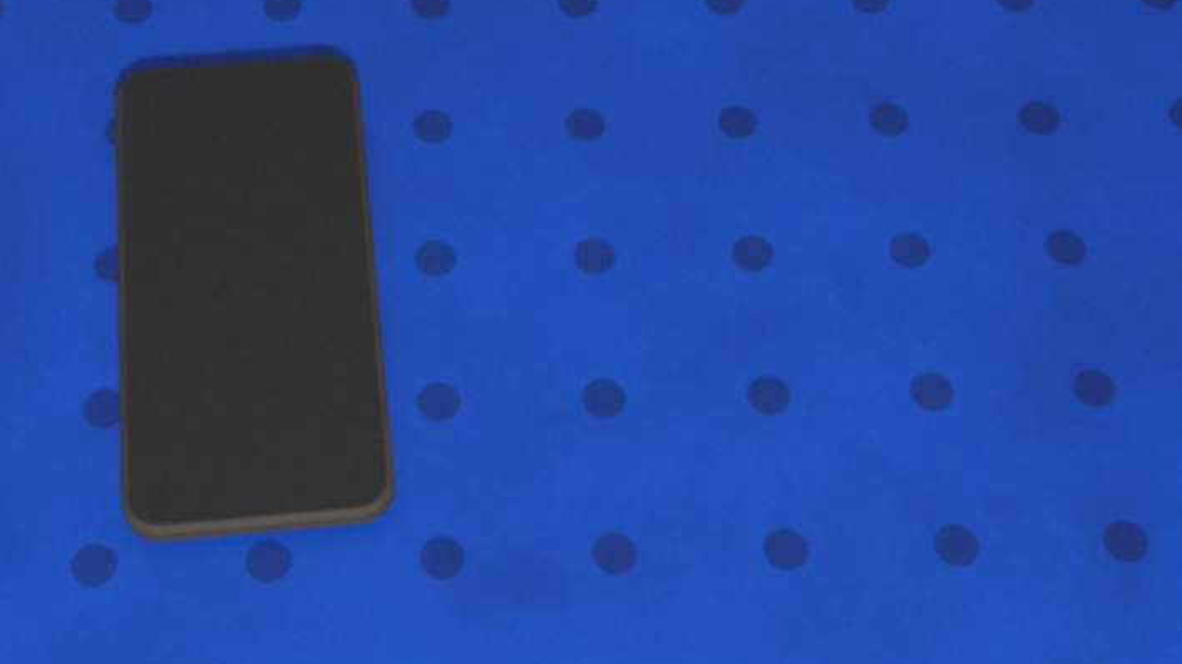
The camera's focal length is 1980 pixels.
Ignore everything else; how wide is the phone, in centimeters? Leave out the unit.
7
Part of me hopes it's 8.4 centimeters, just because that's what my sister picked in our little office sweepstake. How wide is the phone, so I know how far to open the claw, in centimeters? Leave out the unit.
7
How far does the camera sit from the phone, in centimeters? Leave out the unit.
53.7
